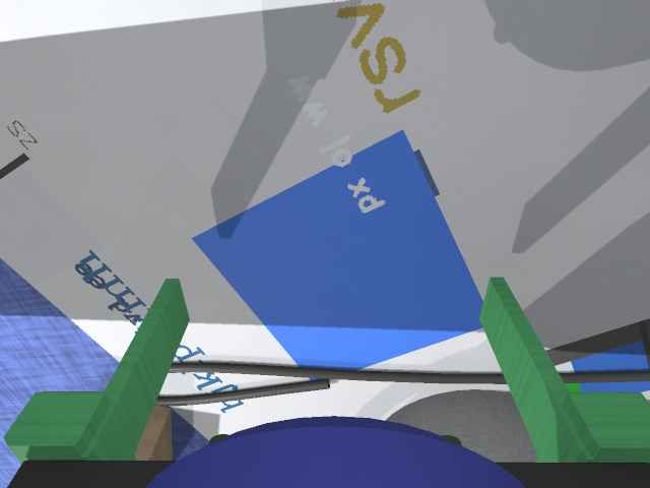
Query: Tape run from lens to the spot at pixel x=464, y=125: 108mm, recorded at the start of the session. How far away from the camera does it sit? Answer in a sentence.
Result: The camera is separated from the spot at pixel x=464, y=125 by 108mm.
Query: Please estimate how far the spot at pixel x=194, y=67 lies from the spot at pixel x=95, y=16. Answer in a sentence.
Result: In the real scene, the spot at pixel x=194, y=67 and the spot at pixel x=95, y=16 are separated by 25mm, point to point.
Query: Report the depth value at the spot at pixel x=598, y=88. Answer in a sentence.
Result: Along the camera's viewing axis, the spot at pixel x=598, y=88 is 102mm out.
